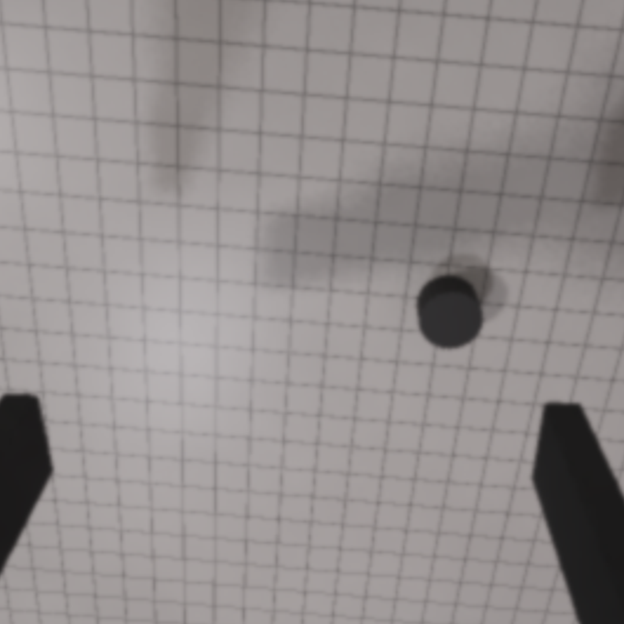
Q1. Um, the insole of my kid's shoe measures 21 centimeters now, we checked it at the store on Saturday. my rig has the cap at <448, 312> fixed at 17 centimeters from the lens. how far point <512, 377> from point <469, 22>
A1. 8.3 centimeters

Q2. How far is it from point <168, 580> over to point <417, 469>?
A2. 8.2 centimeters

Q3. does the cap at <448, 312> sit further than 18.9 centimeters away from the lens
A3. Nope

